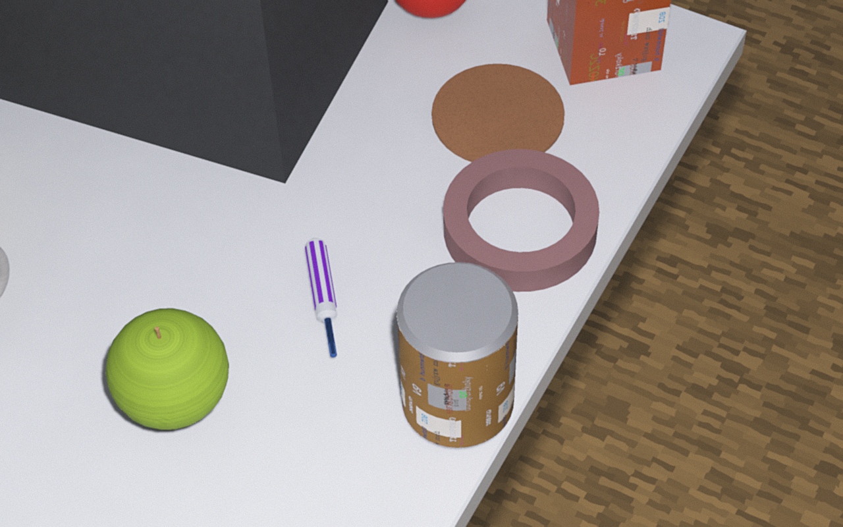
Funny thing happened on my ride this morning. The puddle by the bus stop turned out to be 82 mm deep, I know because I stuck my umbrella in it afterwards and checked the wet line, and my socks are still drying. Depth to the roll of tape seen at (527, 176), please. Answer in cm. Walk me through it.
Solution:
True size ≈ 10.8 cm
Endpoints: (443, 220), (598, 220)
Size in pixels = 598 - 443 = 155 px
Focal length ≈ 1630 px
Distance from the camera = focal length · true size / size in pixels = 1630 · 10.8 / 155 = 113.6 cm
